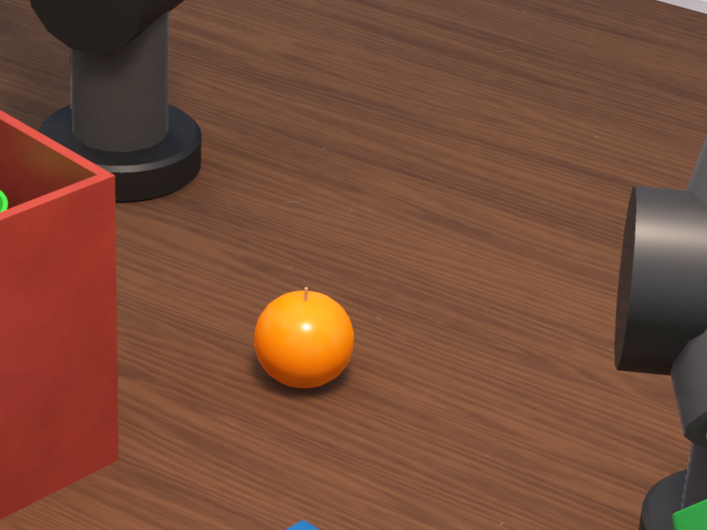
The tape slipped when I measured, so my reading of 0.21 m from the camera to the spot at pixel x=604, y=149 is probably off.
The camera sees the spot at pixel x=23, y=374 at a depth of 1.27 m.
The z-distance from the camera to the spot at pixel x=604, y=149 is 1.81 m.
